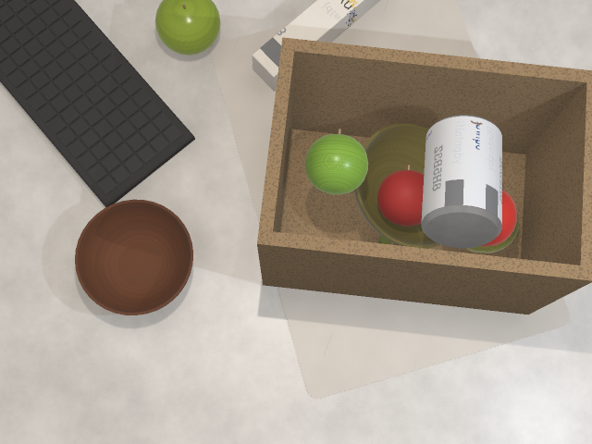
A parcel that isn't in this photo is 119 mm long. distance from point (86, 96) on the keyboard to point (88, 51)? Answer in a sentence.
It comes to 56 mm.
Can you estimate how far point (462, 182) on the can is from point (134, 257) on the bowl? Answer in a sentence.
The distance is about 395 mm.
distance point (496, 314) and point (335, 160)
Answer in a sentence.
My estimate is 286 mm.
